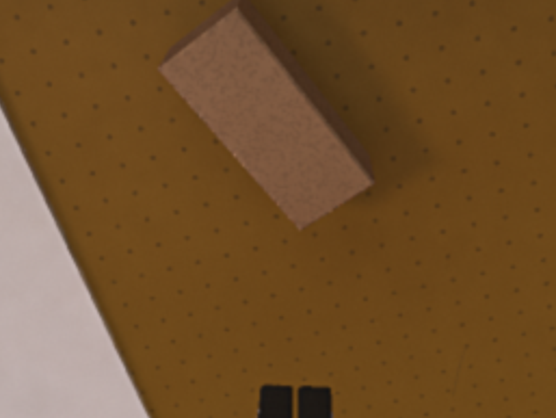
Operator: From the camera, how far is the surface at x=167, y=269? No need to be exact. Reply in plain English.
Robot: The range from the camera to the surface at x=167, y=269 is 23 centimetres.
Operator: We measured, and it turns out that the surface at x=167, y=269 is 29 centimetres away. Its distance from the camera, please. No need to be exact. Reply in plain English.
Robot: The depth of the surface at x=167, y=269 is 29 centimetres.
